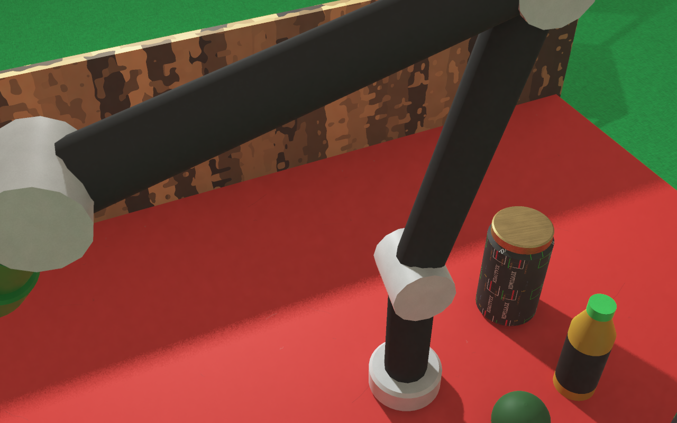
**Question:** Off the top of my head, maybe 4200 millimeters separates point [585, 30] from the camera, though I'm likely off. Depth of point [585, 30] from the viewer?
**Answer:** 3377 millimeters

